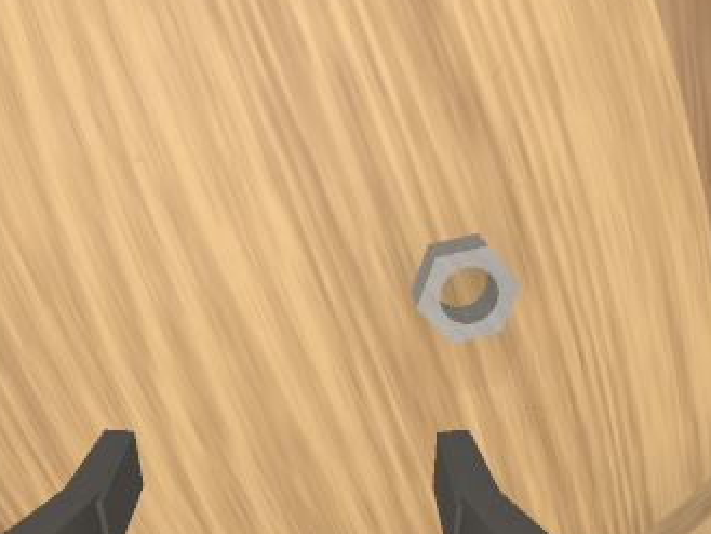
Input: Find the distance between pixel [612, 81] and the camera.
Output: ~22.6 cm.
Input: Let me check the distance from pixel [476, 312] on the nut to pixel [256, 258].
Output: ~8.1 cm.
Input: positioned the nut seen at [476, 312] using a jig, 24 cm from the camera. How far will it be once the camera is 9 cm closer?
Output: 15 cm.
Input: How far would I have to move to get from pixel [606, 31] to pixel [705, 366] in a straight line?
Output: ~14.7 cm.
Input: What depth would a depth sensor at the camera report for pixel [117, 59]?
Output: ~21.7 cm.
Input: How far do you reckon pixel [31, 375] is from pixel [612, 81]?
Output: ~25.2 cm.
